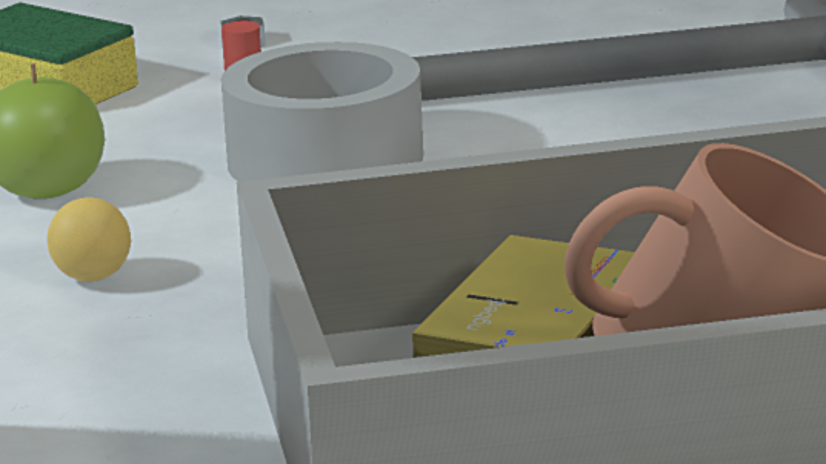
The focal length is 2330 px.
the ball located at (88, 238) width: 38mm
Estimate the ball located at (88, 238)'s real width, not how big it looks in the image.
38mm

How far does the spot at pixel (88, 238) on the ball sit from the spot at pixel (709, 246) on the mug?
331mm

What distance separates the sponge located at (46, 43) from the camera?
1322mm

